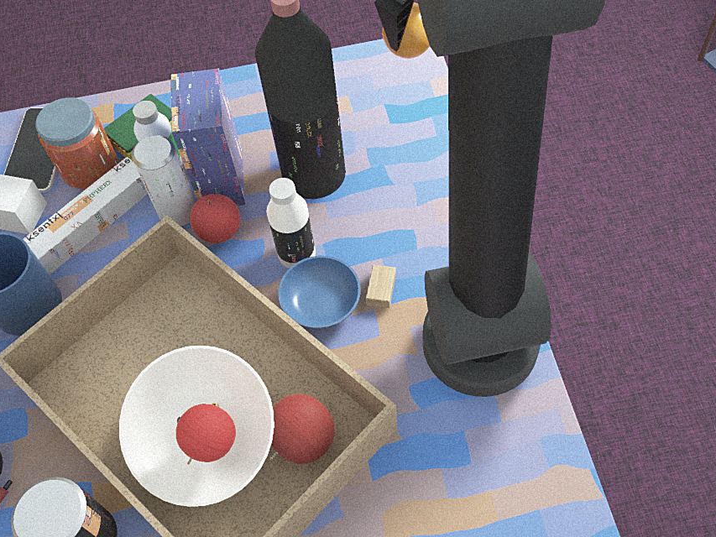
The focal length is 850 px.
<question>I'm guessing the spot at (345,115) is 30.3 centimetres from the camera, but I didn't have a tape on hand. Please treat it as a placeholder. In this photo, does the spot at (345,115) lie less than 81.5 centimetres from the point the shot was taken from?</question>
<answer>No.</answer>
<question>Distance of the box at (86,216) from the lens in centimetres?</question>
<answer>110.8 centimetres.</answer>
